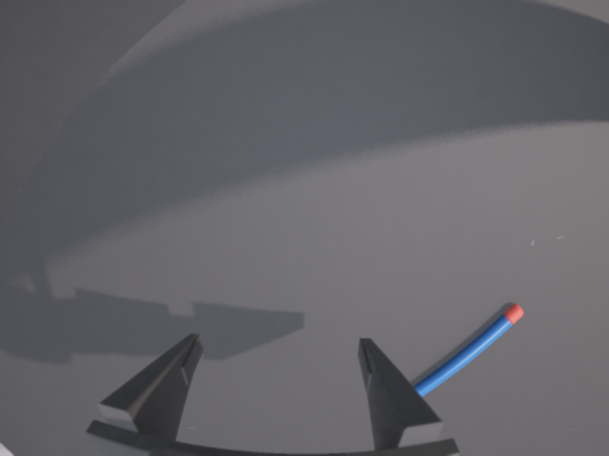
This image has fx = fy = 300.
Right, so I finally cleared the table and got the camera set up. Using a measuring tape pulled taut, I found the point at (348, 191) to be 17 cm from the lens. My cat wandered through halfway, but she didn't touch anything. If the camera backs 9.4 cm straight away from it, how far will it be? 26.4 cm
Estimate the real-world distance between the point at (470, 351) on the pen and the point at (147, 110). approx. 27.5 cm
